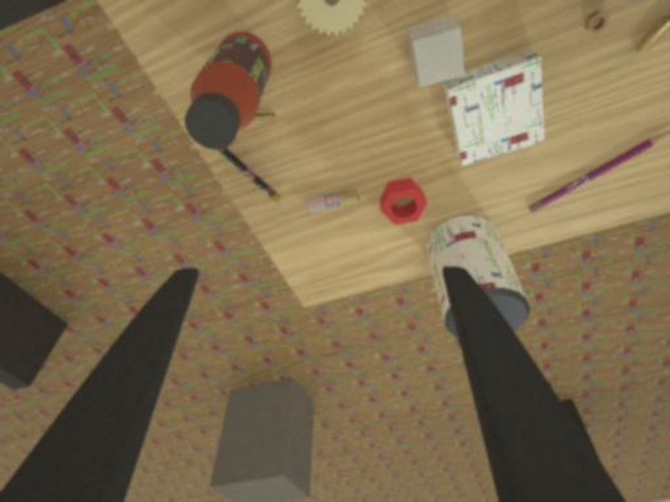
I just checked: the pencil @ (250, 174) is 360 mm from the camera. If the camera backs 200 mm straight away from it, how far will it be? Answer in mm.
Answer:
560 mm
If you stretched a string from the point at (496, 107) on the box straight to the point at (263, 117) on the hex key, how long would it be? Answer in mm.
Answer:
176 mm
